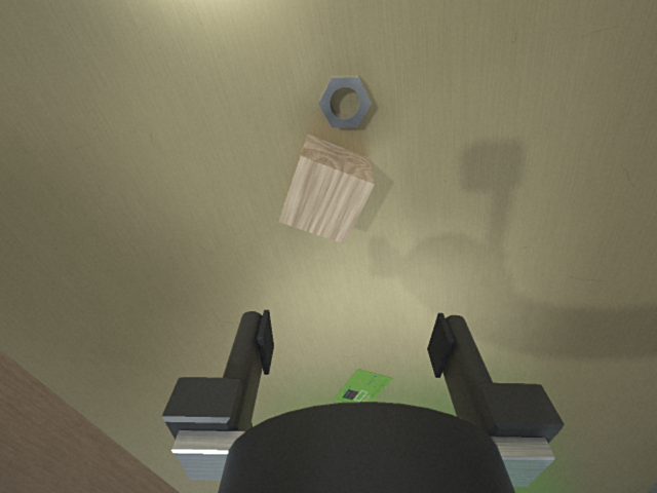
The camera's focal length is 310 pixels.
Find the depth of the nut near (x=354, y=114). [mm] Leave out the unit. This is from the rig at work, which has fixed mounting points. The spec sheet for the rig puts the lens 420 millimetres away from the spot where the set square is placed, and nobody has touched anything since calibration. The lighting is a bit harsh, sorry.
224
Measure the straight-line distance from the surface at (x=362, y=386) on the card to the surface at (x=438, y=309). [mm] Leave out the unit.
174
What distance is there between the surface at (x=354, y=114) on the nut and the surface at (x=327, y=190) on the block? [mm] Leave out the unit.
60
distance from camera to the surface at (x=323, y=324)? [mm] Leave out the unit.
372
